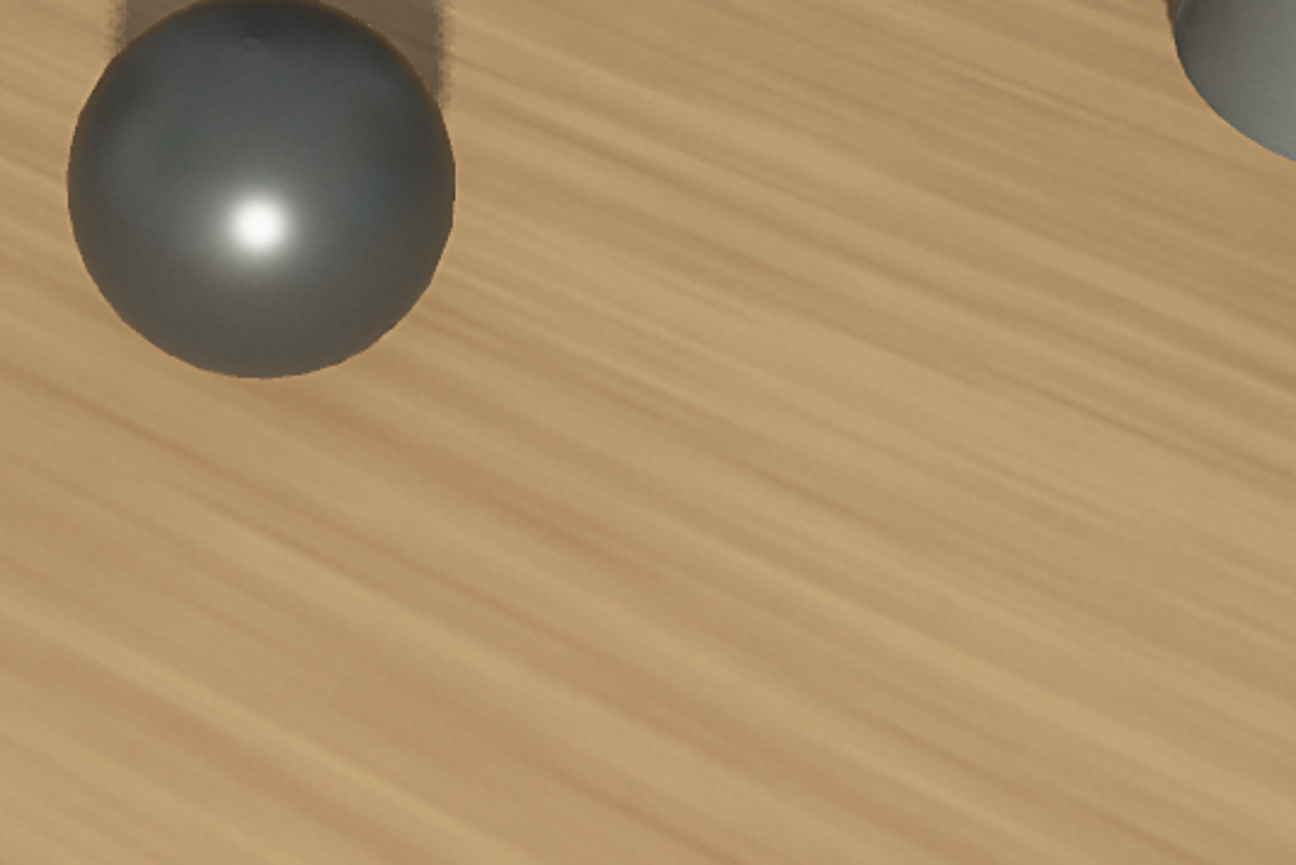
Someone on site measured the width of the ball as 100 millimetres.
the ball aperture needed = 100 millimetres
